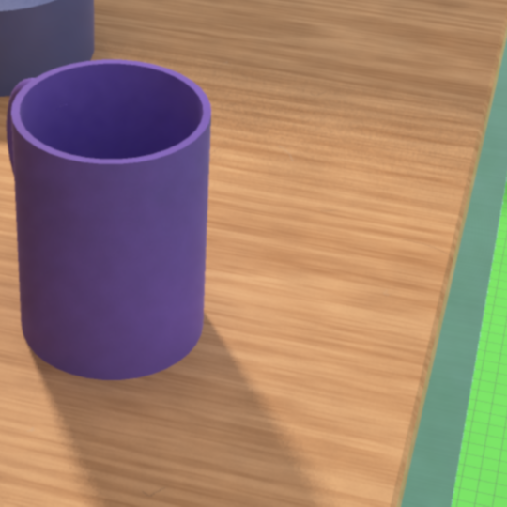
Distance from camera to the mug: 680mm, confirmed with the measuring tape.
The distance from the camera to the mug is 680mm.
